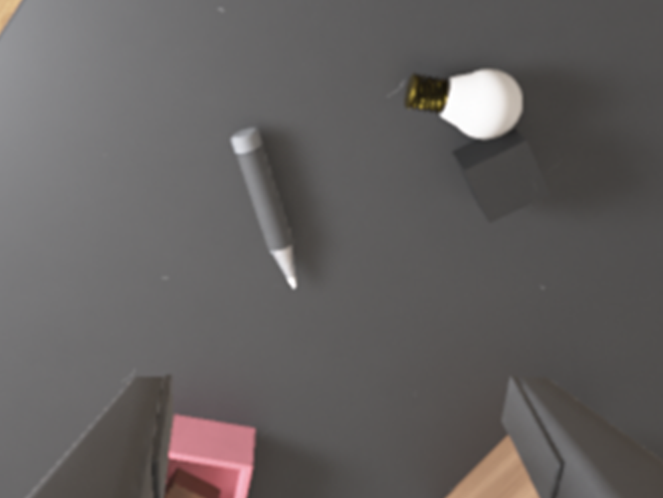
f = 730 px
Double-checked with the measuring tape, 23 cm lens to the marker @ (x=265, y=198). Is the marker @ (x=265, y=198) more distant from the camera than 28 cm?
no

